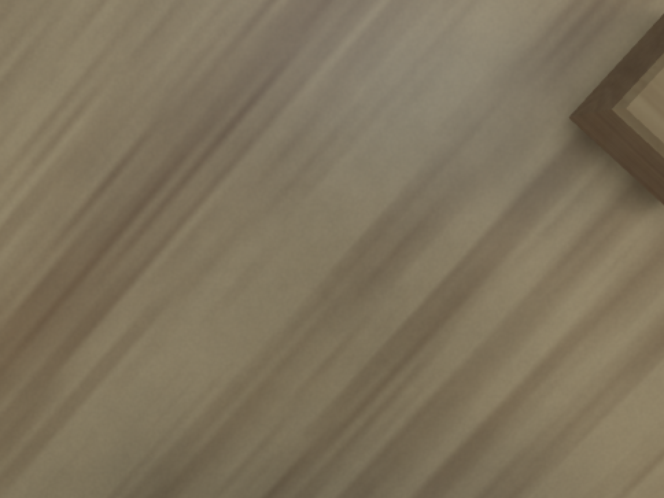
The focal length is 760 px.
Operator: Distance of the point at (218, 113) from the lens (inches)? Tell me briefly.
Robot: Its depth is about 6.1 in.
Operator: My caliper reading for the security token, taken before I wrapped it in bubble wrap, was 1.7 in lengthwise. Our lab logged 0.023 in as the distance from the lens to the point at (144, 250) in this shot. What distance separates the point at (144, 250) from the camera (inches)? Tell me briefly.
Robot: I think there's been a mix-up: it looks like 6.2 in, not 0.023 in.
